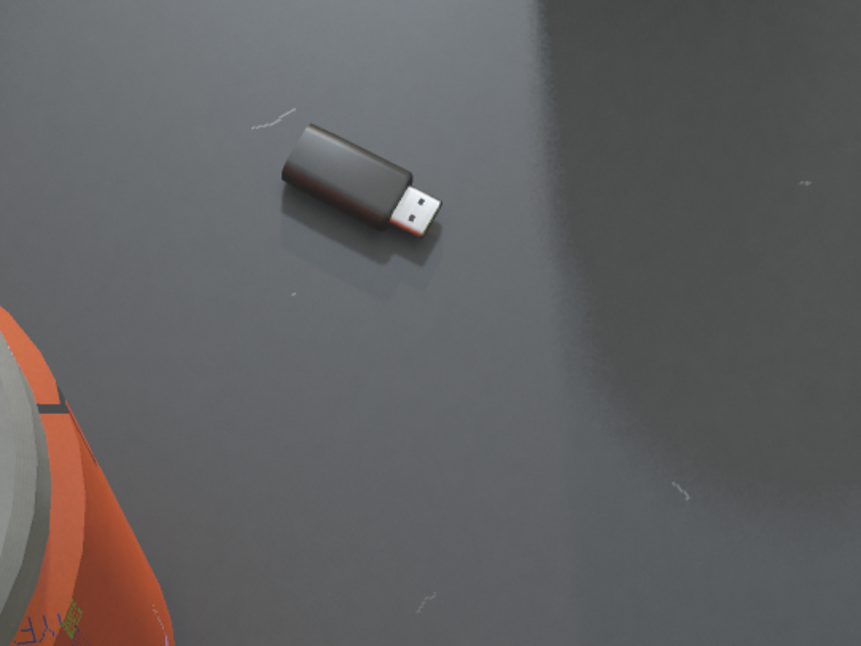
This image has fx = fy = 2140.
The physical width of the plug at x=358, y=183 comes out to 0.012 meters.
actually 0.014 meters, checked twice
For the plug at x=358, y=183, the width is 0.014 meters.
